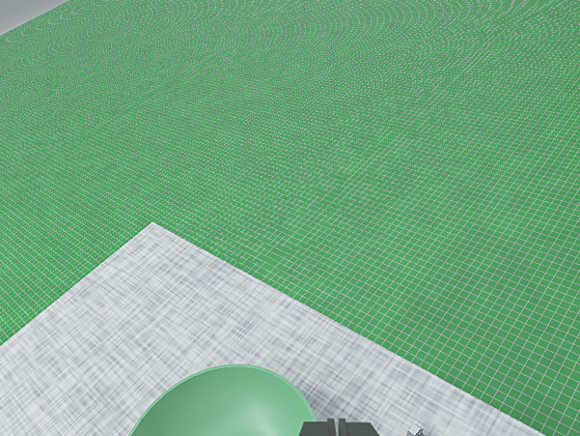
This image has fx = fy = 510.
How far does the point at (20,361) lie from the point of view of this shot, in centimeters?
57.6 centimeters

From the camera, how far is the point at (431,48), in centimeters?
218.7 centimeters

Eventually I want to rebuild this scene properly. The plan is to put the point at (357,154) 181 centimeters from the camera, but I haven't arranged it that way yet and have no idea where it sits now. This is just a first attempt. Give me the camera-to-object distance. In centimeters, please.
175.5 centimeters

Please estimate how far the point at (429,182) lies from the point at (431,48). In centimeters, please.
89.7 centimeters

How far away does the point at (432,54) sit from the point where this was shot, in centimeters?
214.8 centimeters

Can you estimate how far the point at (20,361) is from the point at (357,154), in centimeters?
135.3 centimeters

